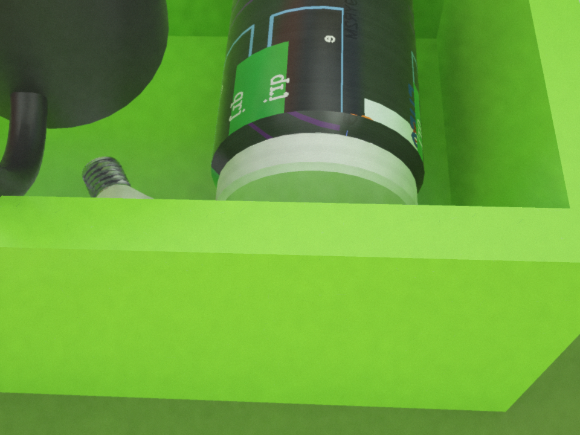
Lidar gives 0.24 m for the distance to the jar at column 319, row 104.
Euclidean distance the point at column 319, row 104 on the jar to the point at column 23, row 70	0.101 m
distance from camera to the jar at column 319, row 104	0.24 m
